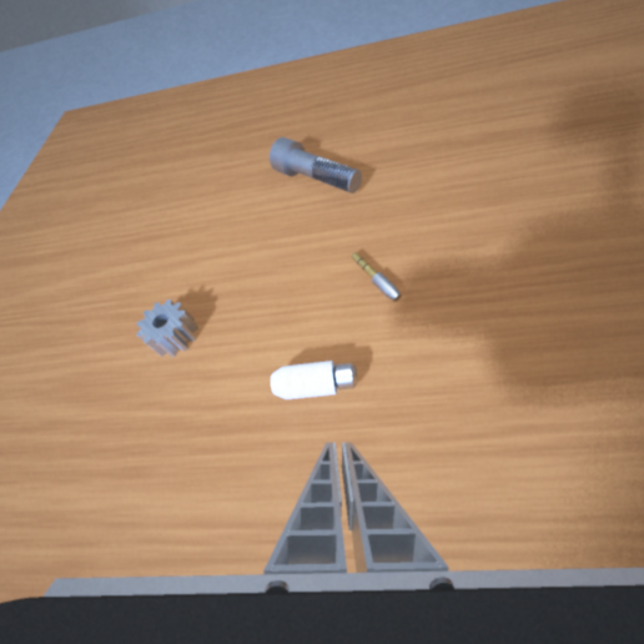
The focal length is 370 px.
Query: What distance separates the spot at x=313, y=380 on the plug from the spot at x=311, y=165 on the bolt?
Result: approximately 206 millimetres
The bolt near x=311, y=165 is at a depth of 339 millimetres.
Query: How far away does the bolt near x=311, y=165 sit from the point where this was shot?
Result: 339 millimetres
